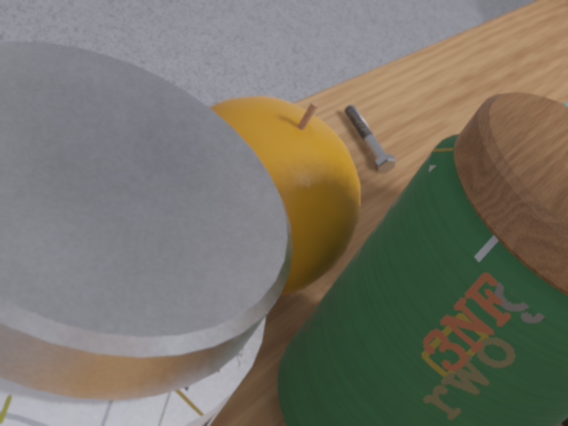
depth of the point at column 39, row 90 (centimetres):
14.6
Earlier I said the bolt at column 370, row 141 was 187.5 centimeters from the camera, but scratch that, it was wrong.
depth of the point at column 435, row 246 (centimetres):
21
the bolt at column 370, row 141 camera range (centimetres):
40.7
